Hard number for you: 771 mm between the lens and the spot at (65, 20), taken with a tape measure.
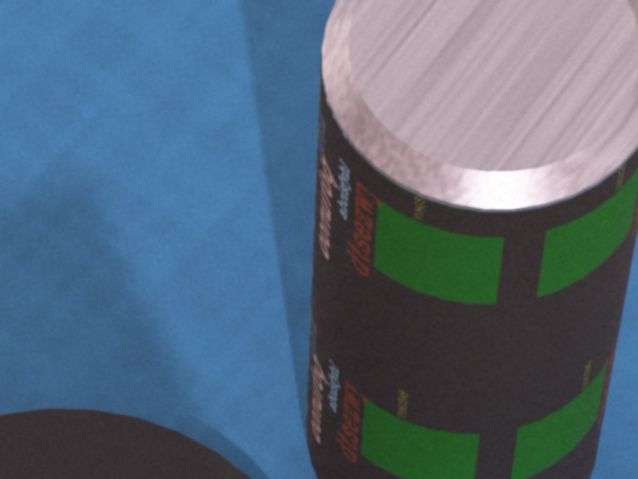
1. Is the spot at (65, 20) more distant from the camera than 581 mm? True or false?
True
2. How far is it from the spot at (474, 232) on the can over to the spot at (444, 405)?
Approx. 58 mm
